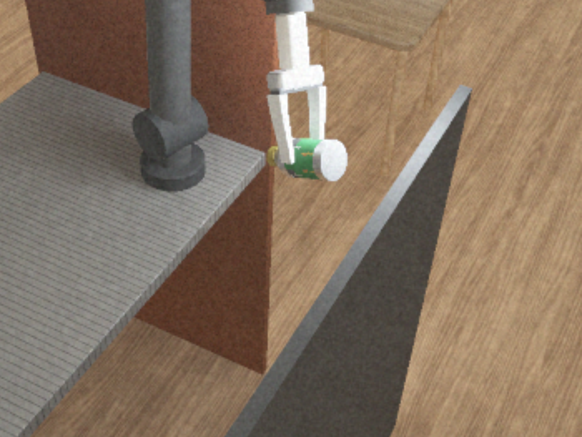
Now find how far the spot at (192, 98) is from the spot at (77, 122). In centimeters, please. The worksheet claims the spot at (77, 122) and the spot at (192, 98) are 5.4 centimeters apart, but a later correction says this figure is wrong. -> roughly 28.9 centimeters
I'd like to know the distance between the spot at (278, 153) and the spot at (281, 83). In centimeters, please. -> roughly 10.9 centimeters
